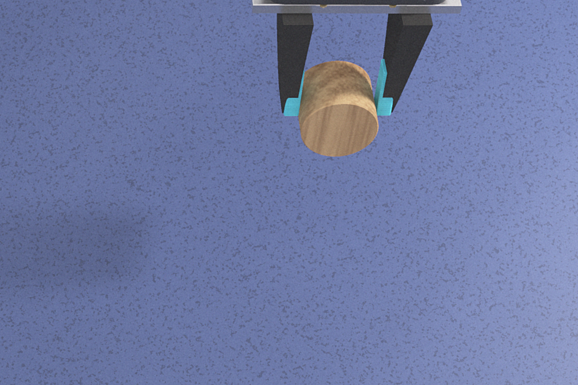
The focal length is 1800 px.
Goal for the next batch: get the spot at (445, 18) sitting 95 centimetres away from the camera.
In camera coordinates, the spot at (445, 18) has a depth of 109.9 centimetres.
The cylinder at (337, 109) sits 91.7 centimetres from the camera.
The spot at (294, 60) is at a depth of 89.4 centimetres.
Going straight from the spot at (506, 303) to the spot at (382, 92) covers 15.6 centimetres.
